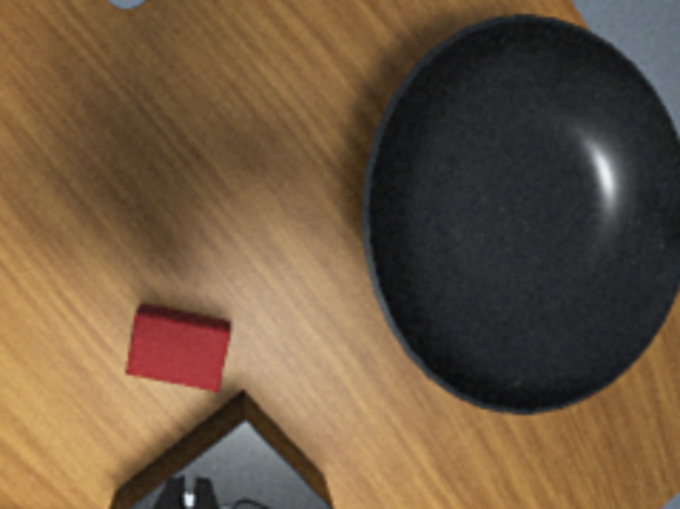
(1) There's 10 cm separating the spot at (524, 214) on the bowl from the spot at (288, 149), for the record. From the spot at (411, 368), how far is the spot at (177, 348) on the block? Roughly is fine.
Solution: 10 cm.
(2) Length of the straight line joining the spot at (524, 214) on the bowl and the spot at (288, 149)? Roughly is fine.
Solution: 10 cm.
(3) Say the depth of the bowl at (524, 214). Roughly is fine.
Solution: 22 cm.
